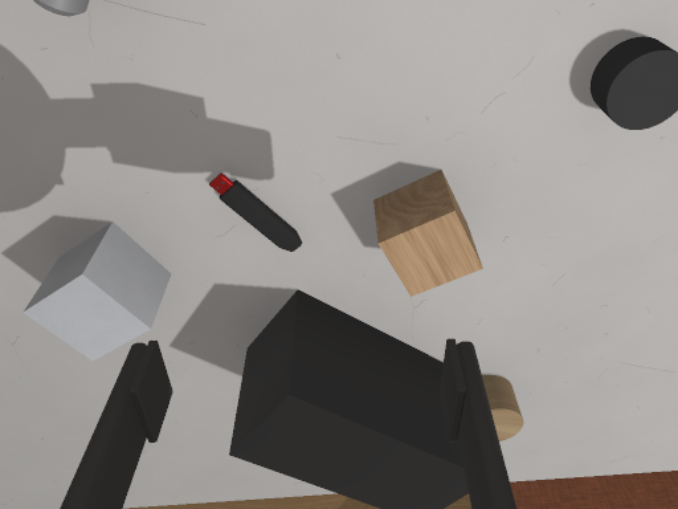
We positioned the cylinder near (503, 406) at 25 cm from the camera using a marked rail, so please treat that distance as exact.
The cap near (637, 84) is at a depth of 16 cm.
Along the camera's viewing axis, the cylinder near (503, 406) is 25 cm out.
